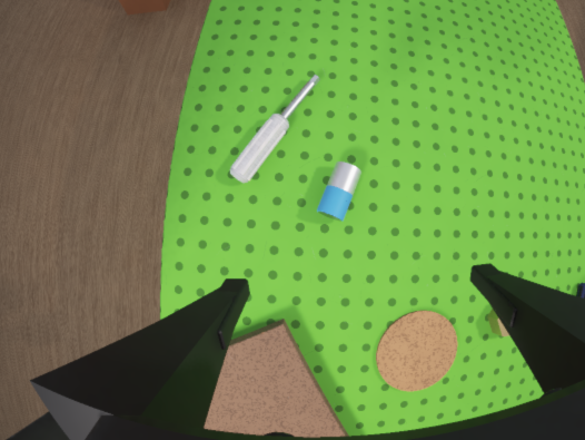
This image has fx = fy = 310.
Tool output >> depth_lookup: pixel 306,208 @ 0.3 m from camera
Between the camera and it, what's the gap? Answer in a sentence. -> The distance between the lens and pixel 306,208 is 0.3 m.
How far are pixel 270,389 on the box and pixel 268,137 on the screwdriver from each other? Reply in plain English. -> Straight-line distance, pixel 270,389 on the box to pixel 268,137 on the screwdriver: 0.234 m.
